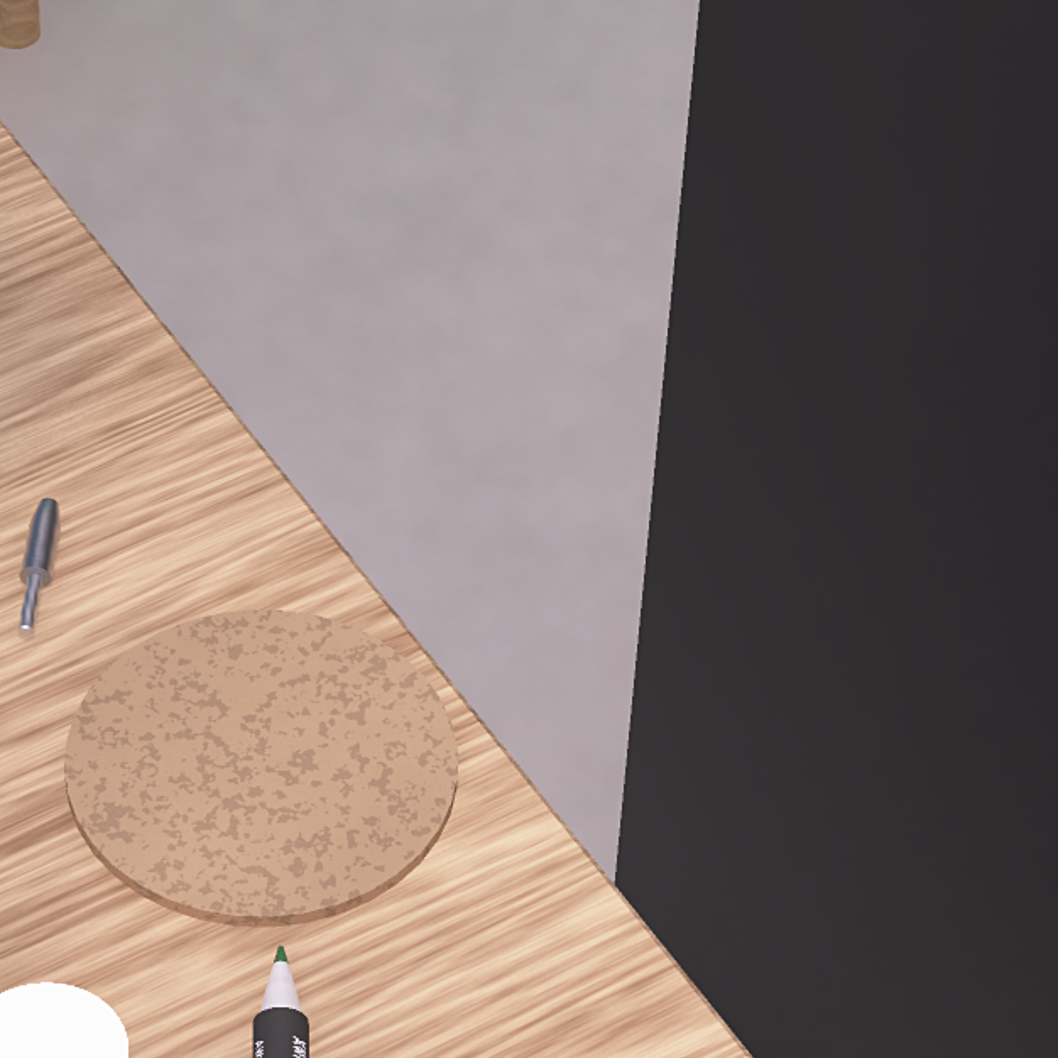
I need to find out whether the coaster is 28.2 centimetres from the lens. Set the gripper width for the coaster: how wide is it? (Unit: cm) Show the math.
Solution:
Depth ≈ 96.6 cm
Endpoints: (65, 768), (457, 768)
Apparent size = 457 - 65 = 392 px
Focal length ≈ 4080 px
Real size = depth * apparent size / focal length = 96.6 * 392 / 4080 = 9.3 cm
